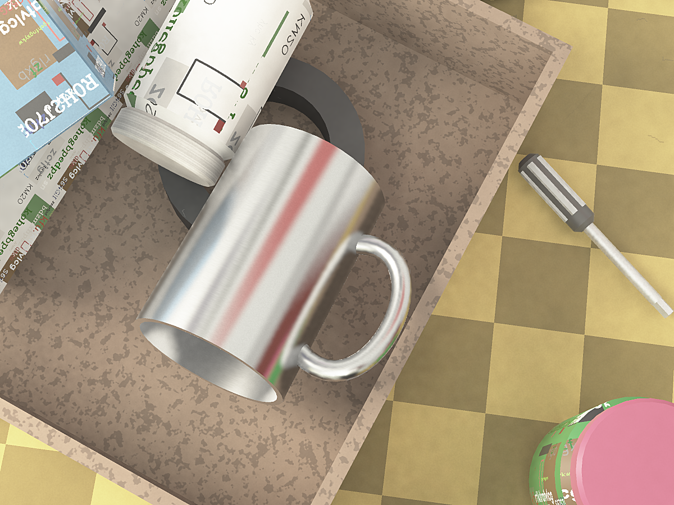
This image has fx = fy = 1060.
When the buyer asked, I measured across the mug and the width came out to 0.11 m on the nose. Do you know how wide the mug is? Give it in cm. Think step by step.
True size = 11.0 cm (your figure)
No estimate is needed, so the answer is 11.0 cm.
